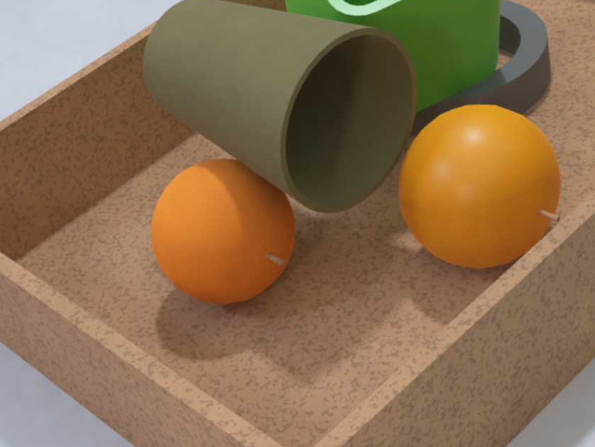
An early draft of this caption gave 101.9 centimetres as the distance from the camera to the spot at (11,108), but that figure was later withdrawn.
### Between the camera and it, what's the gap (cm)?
About 78.9 centimetres.

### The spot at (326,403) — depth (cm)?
About 52.7 centimetres.

